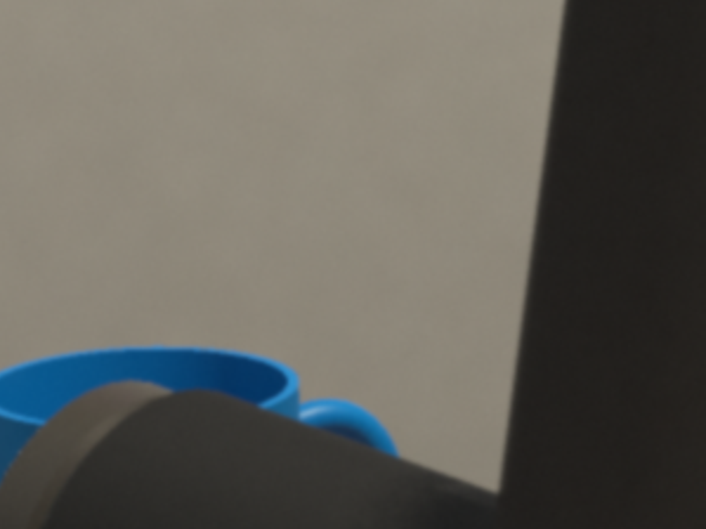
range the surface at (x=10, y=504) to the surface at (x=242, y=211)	322.2 cm
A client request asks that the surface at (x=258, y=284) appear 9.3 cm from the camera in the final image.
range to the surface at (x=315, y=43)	412.7 cm
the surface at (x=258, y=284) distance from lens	417.2 cm
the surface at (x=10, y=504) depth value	93.5 cm
